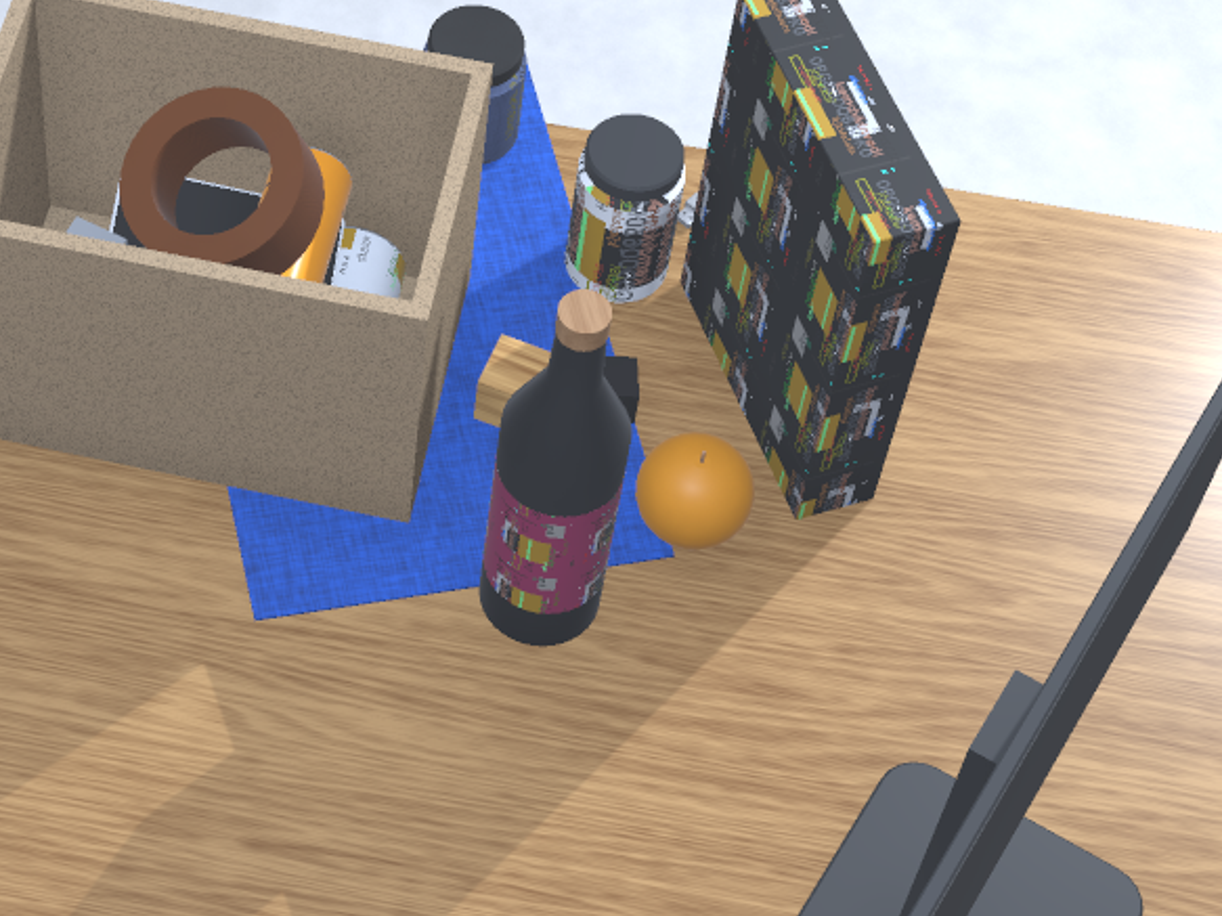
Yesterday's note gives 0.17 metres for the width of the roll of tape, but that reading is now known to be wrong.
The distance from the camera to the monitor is 1.82 metres.
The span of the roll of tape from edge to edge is 0.12 metres.
